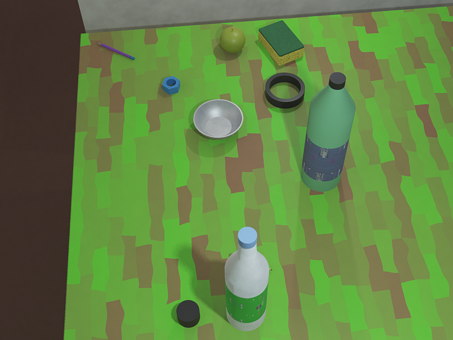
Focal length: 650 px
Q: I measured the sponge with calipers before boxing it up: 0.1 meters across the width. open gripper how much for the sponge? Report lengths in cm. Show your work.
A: Actual span = 10.0 cm (given)
Answer: 10.0 cm
